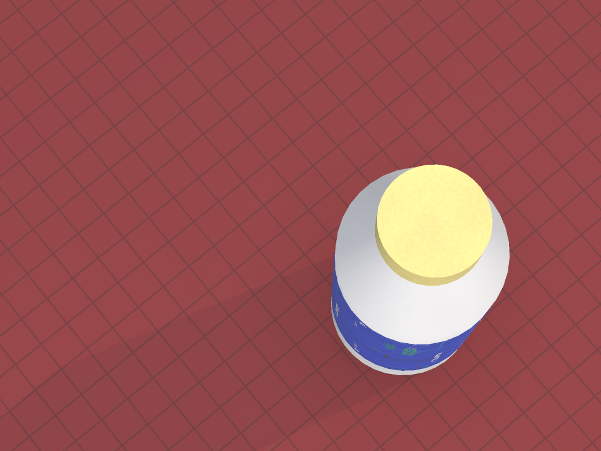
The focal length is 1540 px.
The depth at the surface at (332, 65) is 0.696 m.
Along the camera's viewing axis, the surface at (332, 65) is 0.696 m out.
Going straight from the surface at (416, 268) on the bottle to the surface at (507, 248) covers 0.066 m.
